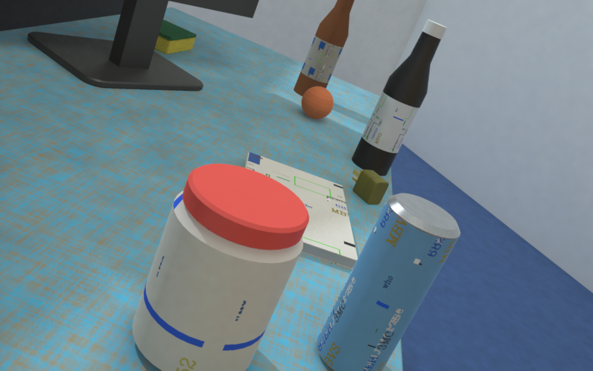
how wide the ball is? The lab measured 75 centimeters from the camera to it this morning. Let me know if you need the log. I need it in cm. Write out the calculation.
Depth = 75.0 cm (your figure)
Opposite edges: (306, 114), (328, 91)
Span in the image = √((328 - 306)² + (114 - 91)²) = 32 px
Focal length ≈ 570 px
Actual span = depth × span in the image / focal length = 75.0 × 32 / 570 = 4.2 cm
